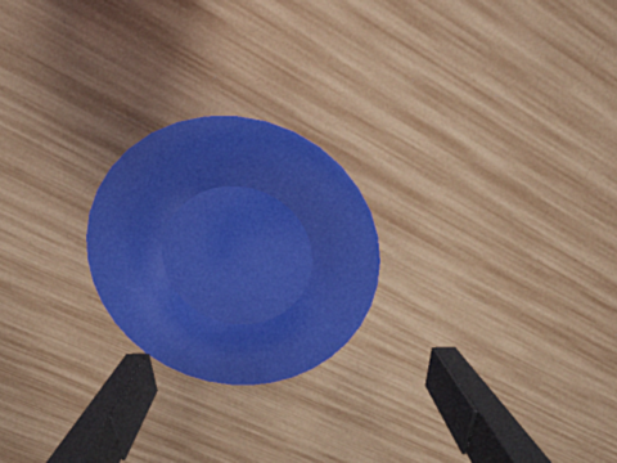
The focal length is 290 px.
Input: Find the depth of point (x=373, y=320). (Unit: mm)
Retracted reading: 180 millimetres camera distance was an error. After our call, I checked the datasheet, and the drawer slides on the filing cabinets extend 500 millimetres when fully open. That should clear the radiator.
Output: 183 millimetres
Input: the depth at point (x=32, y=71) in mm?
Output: 128 millimetres
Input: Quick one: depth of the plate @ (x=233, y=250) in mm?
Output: 159 millimetres
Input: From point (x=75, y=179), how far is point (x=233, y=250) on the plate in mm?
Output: 92 millimetres
